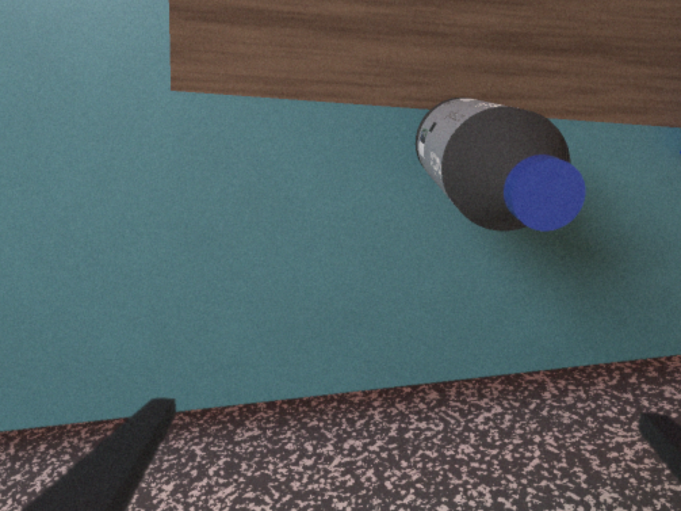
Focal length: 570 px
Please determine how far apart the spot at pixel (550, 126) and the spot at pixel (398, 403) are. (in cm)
43.8 cm.
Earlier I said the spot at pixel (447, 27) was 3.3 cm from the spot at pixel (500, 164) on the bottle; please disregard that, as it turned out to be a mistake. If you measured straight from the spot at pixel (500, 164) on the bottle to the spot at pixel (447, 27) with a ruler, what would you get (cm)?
18.1 cm.
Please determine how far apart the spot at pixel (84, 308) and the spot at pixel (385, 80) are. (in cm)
29.7 cm.
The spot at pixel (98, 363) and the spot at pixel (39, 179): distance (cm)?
15.7 cm.
